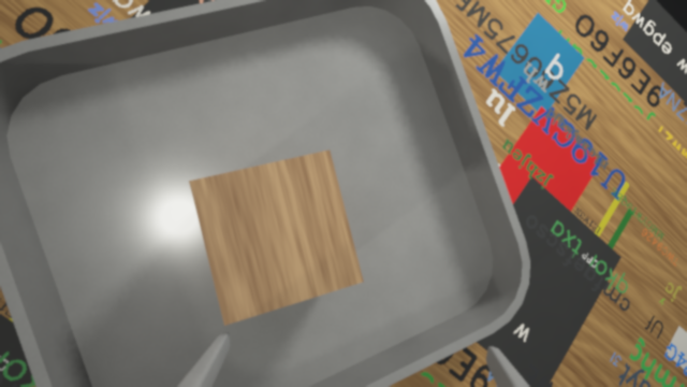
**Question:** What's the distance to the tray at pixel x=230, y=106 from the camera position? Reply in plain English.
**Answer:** Around 185 mm.

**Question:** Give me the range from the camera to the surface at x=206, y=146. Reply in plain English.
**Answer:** Somewhere near 181 mm.

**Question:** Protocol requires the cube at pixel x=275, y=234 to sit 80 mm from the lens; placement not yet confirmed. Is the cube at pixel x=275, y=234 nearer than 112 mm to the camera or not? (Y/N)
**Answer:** N

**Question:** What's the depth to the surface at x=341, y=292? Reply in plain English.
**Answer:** The depth is 190 mm.

